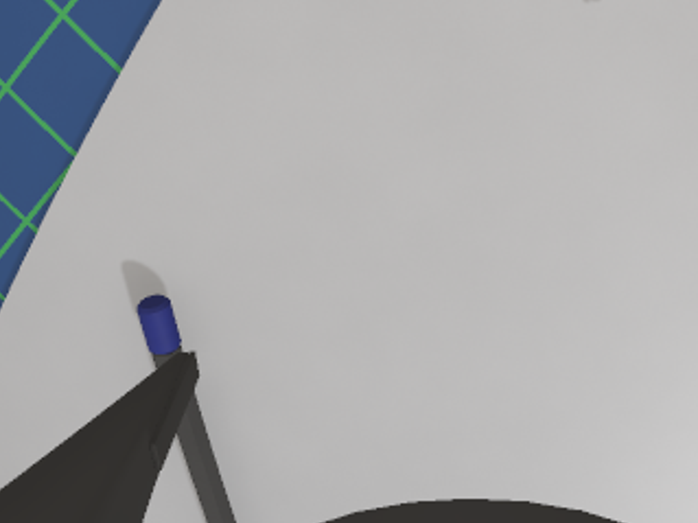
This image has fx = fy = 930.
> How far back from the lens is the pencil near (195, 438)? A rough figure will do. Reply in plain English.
About 25 centimetres from the camera.
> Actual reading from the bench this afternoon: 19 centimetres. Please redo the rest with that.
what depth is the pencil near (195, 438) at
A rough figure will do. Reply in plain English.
Based on your figure, 19 centimetres.
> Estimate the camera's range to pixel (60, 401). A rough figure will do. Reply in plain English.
That's 20 centimetres.
